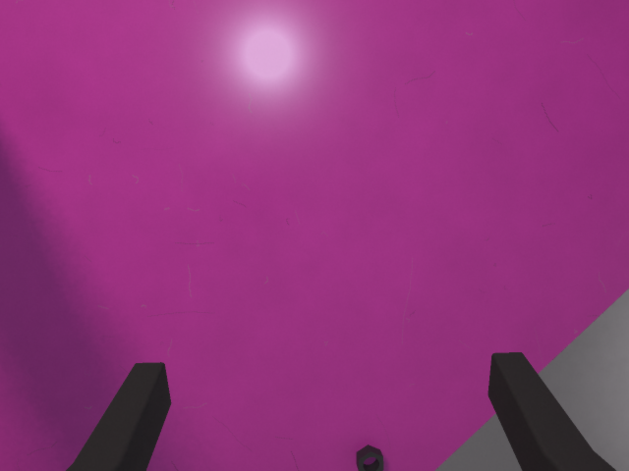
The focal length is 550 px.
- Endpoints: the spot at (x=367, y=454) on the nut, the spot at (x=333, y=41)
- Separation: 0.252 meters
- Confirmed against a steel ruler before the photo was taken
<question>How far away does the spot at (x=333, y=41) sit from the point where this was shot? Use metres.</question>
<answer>0.311</answer>
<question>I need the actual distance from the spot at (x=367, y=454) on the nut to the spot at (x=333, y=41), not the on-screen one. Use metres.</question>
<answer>0.252</answer>
